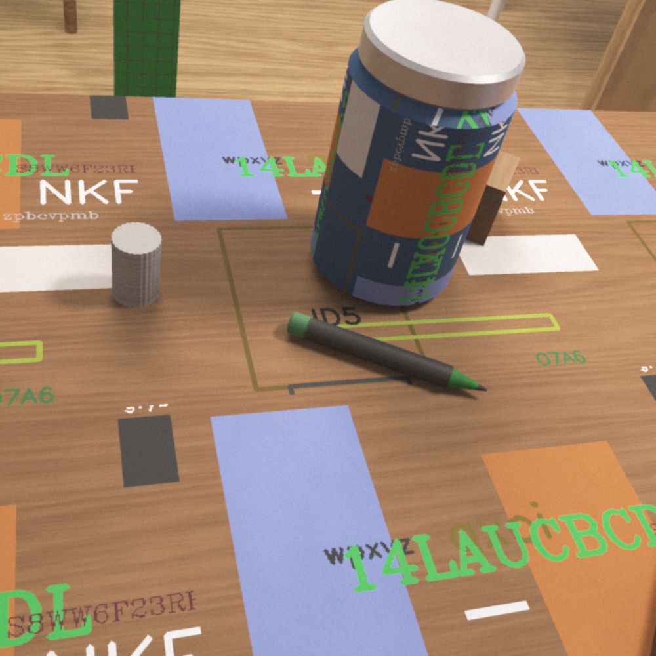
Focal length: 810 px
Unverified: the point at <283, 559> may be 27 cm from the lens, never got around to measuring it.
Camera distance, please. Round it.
approximately 29 cm

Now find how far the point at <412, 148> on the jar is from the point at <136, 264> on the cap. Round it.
approximately 13 cm

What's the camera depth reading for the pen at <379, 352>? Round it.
approximately 36 cm

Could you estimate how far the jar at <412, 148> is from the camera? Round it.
approximately 32 cm

